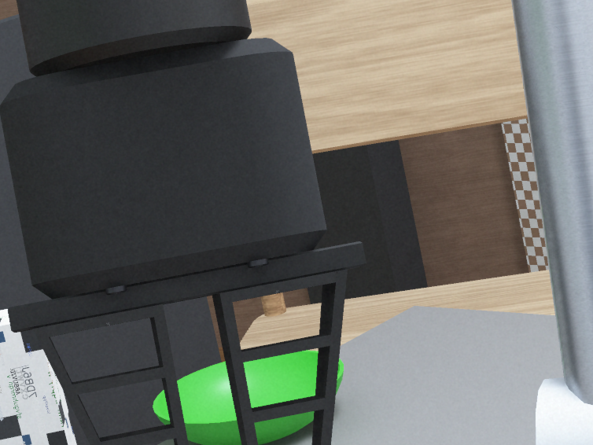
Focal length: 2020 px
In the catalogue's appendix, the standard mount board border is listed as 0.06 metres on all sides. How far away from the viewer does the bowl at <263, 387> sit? 1.56 metres
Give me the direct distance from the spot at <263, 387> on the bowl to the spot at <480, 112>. 0.92 metres
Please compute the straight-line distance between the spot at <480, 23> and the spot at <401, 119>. 0.15 metres
